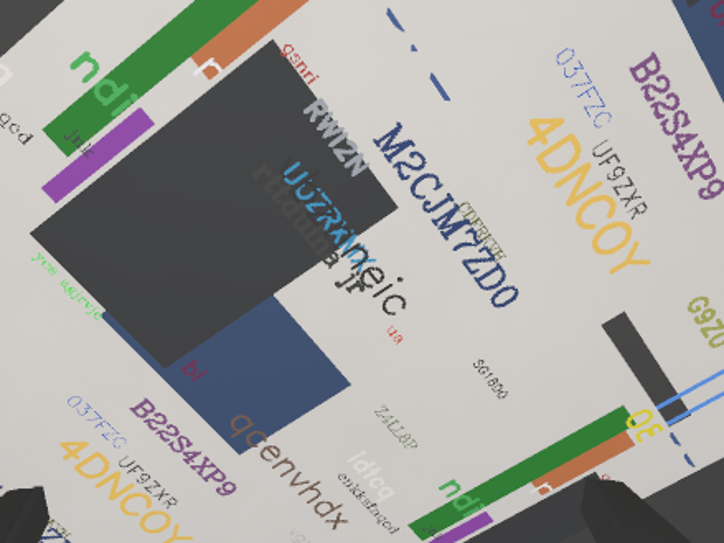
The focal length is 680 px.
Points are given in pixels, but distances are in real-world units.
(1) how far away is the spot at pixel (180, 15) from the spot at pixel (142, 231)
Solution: 54mm
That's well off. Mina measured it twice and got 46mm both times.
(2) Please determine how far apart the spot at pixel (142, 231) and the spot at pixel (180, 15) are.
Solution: 46mm
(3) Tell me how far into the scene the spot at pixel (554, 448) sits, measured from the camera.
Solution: The depth is 178mm.
